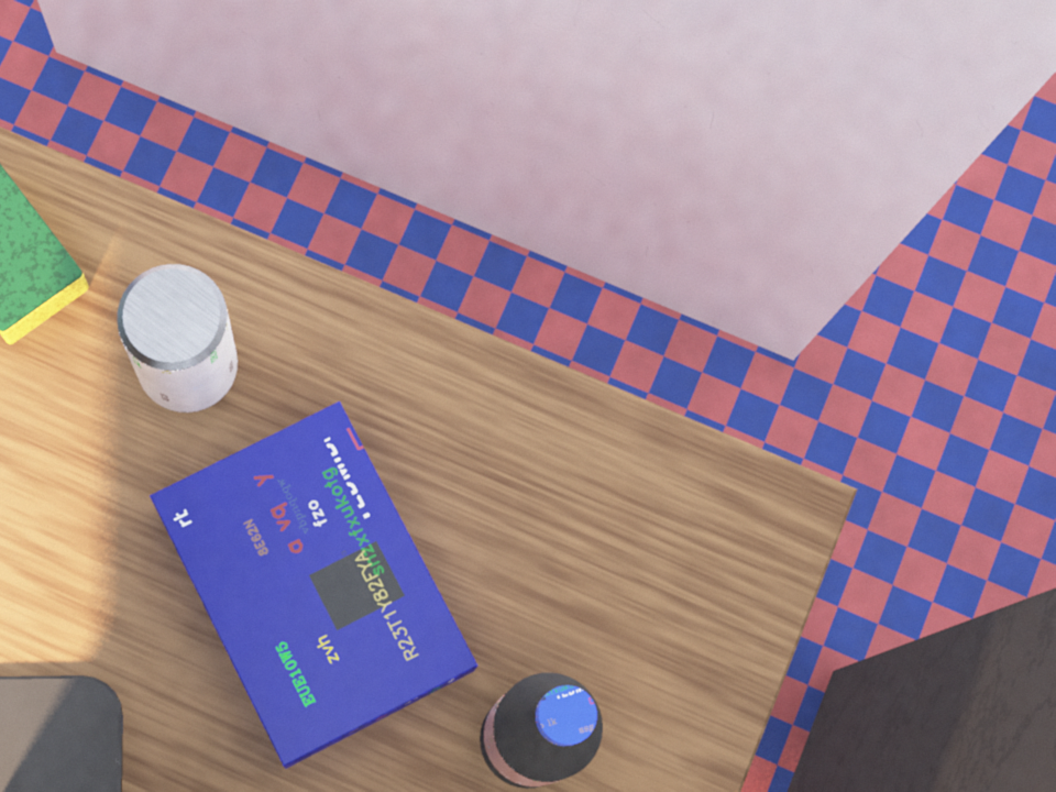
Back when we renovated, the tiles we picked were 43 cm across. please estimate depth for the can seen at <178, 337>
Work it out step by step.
Physical size ≈ 6.3 cm
Edge pixels: (127, 351), (229, 325)
Apparent size = √((229 − 127)² + (351 − 325)²) = 105 px
Focal length ≈ 1950 px
Distance from the camera = focal length × physical size / apparent size = 1950 × 6.3 / 105 = 117.0 cm
